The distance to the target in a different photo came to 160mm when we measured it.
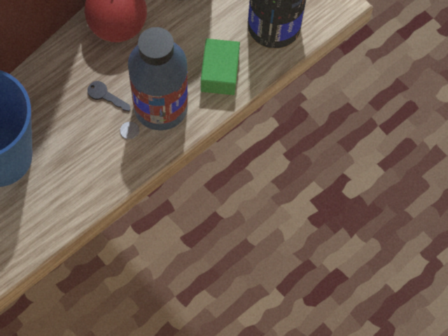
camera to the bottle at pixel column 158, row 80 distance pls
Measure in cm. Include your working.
Actual span ≈ 5.0 cm
Endpoints: (130, 79), (187, 78)
Span in the image = √((187 - 130)² + (79 - 78)²) = 57 px
Focal length ≈ 970 px
Depth = focal length · actual span / span in the image = 970 · 5.0 / 57 = 85.1 cm
